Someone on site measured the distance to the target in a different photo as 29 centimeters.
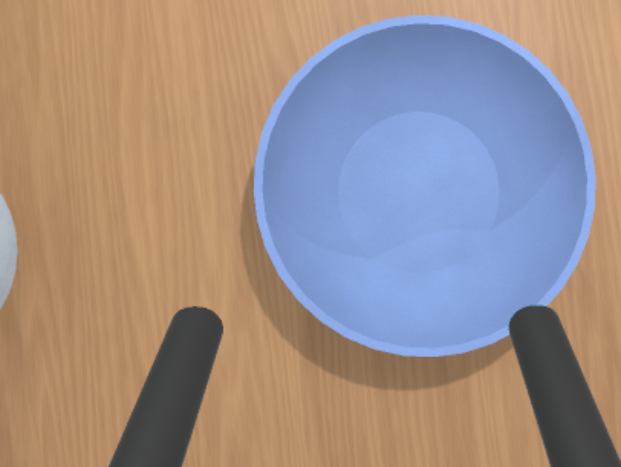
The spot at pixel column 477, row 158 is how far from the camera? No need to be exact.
Maybe 29 centimeters.
